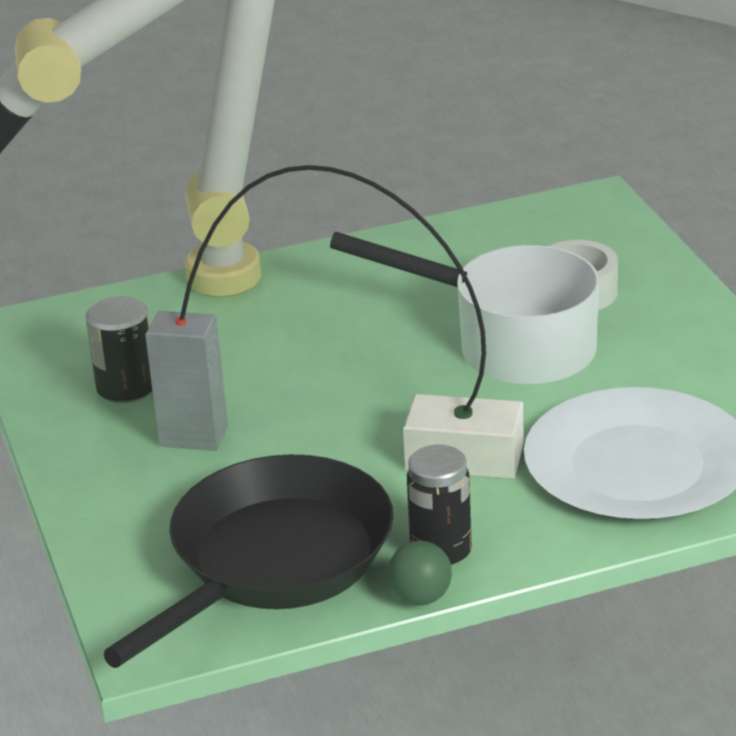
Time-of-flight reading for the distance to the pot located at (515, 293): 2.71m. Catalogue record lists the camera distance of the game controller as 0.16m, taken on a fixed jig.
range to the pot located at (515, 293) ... 2.71m
